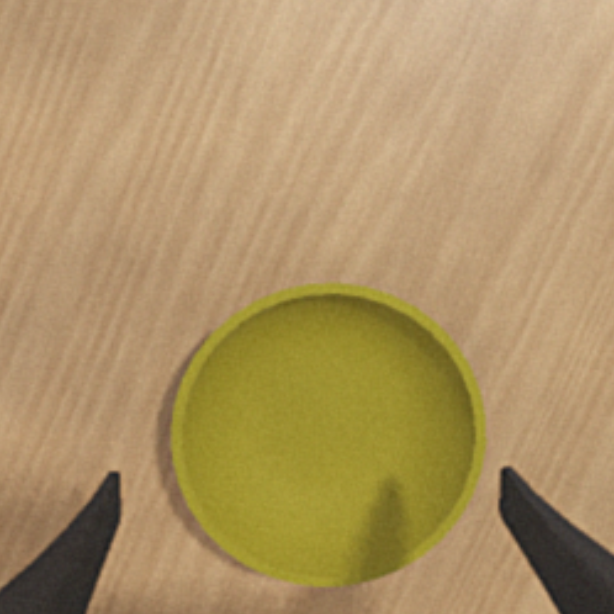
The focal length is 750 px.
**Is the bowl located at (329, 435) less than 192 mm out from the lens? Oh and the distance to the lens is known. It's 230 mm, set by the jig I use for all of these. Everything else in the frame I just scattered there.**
No.

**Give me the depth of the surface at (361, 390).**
~227 mm.

